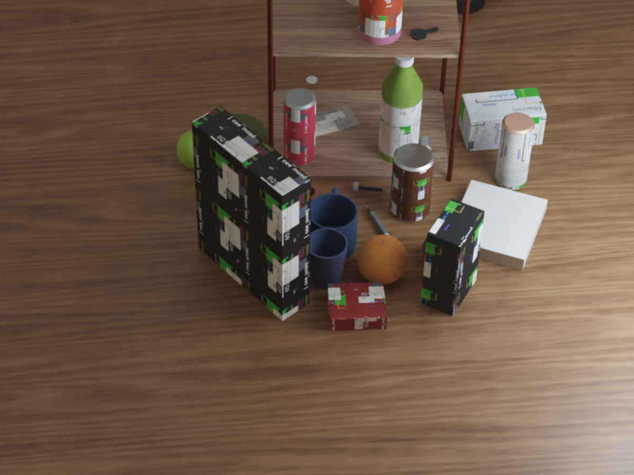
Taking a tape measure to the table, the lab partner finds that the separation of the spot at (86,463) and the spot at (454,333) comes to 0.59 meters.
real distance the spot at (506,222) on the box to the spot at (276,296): 0.41 meters
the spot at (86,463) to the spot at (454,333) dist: 0.59 meters
